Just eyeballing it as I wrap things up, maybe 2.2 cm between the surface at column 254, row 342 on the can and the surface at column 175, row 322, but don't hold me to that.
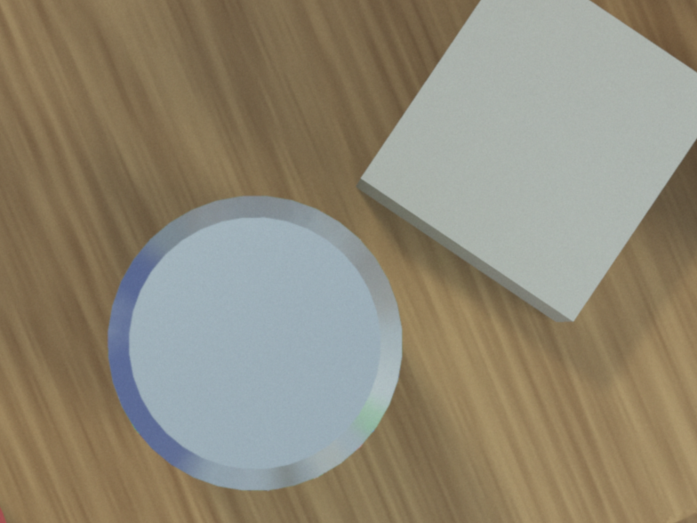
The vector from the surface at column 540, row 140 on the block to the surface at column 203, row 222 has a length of 11.7 cm.
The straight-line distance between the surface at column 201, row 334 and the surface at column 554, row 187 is 12.2 cm.
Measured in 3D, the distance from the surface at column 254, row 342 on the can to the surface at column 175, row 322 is 1.5 cm.
